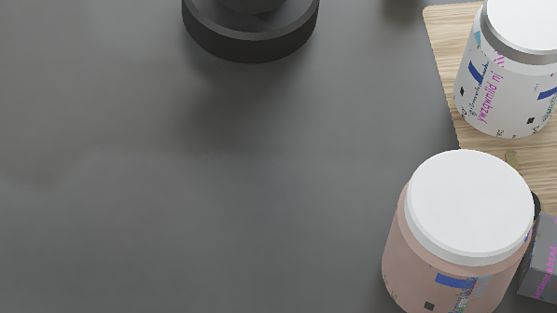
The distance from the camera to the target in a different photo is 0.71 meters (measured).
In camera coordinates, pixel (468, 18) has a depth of 0.93 meters.
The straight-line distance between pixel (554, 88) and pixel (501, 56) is 0.05 meters.
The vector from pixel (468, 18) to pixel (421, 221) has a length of 0.27 meters.
